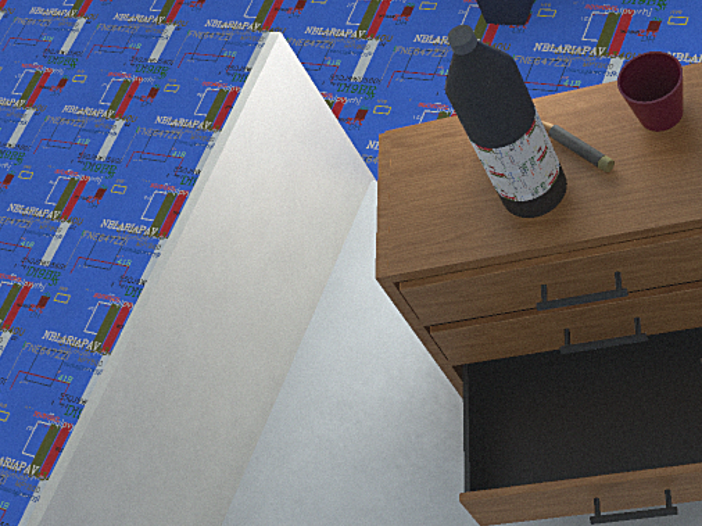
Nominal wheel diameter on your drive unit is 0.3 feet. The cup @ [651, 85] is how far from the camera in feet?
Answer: approx. 5.5 feet
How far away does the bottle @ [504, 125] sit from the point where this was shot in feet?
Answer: approx. 5 feet
